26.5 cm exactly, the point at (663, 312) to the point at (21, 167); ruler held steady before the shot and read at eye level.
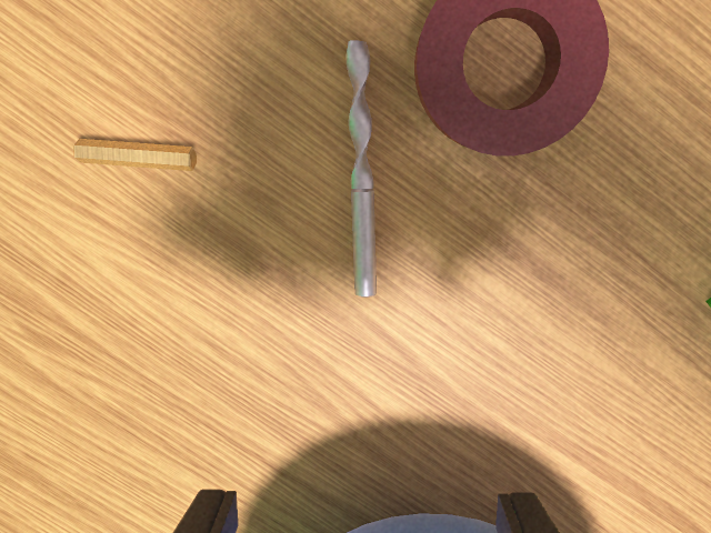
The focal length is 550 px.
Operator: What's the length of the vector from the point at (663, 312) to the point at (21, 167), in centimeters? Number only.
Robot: 26.5
